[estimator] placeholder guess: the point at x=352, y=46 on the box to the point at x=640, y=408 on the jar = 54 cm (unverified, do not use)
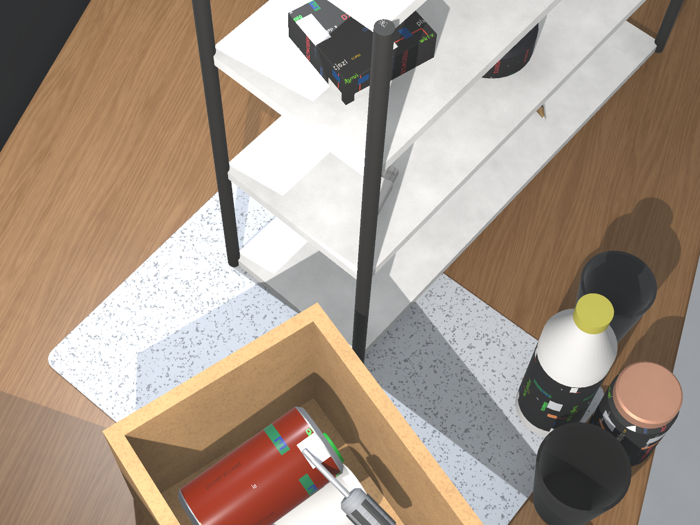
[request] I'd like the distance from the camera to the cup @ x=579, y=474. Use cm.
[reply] 105.7 cm
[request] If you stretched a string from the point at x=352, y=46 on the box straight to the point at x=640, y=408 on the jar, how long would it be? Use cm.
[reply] 39.6 cm
